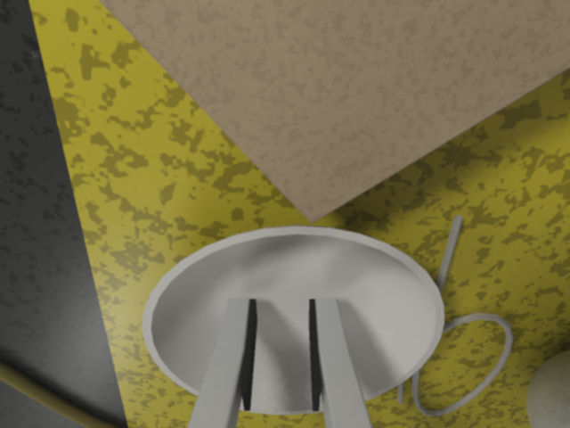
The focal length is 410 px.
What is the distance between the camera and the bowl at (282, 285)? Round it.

16 centimetres

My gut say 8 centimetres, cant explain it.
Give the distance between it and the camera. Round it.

16 centimetres

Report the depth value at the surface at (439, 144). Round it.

10 centimetres

